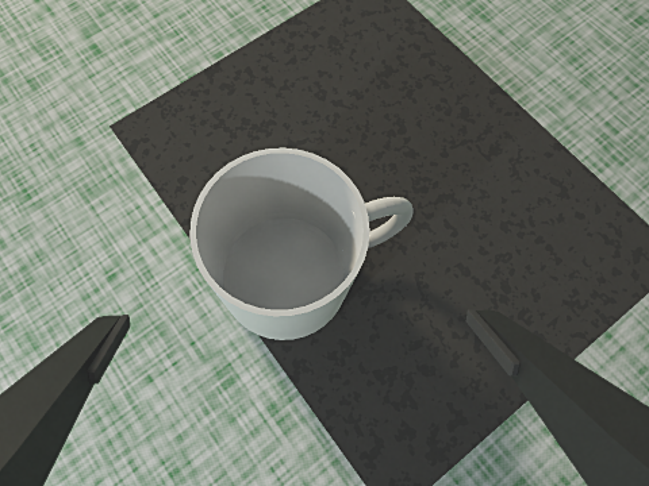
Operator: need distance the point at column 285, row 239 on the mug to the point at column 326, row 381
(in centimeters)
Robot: 10
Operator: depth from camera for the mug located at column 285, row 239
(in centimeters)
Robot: 32.2
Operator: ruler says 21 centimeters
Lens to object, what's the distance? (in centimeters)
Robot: 21
